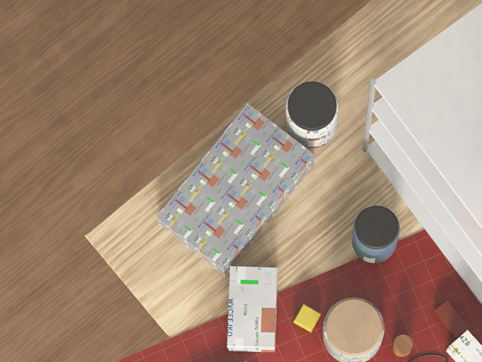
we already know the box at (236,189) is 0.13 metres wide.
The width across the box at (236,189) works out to 0.13 metres.
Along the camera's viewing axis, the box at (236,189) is 3.48 metres out.
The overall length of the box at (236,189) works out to 0.21 metres.
